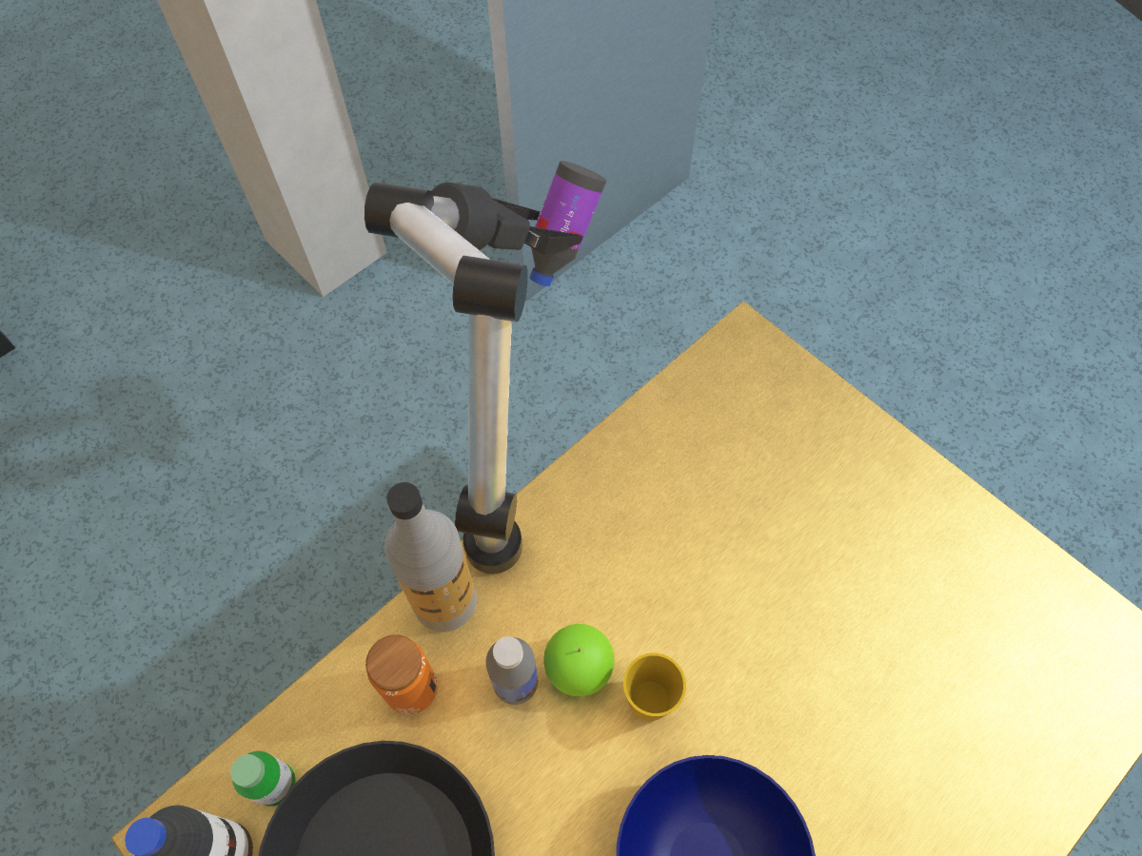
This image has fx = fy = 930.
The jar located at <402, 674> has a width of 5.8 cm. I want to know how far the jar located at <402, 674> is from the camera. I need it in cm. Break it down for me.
True size ≈ 5.8 cm (your figure)
Edges: (376, 689), (426, 659)
Apparent size = √((426 − 376)² + (689 − 659)²) = 58 px
Distance = focal length × true size ÷ apparent size = 930 × 5.8 ÷ 58 = 93.0 cm
